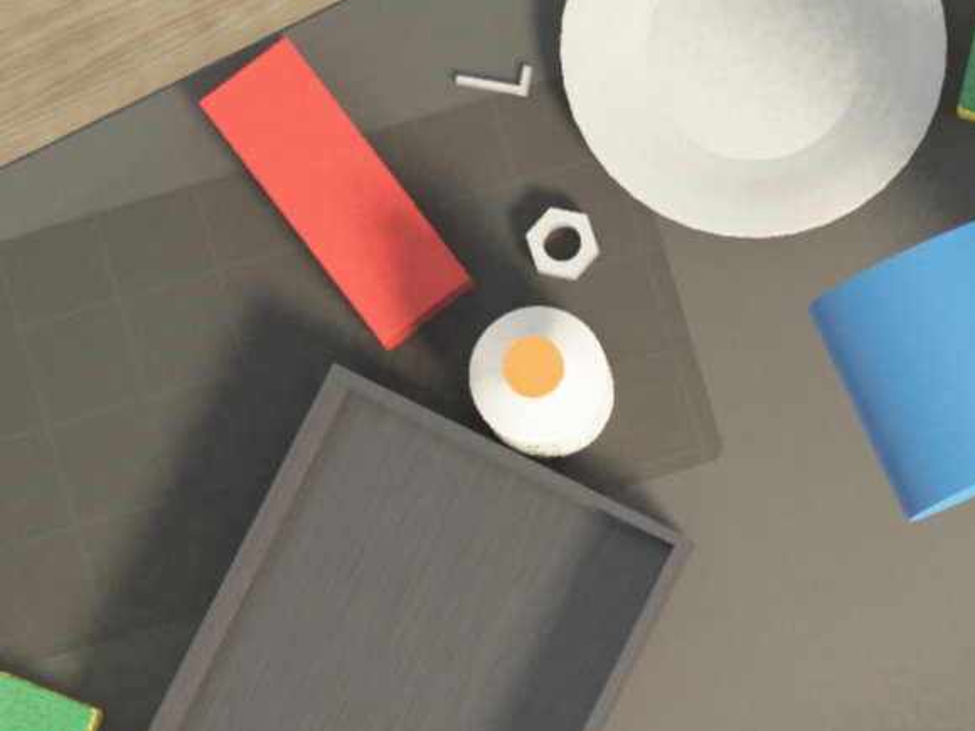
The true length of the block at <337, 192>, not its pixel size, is 0.16 m.
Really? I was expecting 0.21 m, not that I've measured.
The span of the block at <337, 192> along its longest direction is 0.16 m.
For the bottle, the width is 0.07 m.
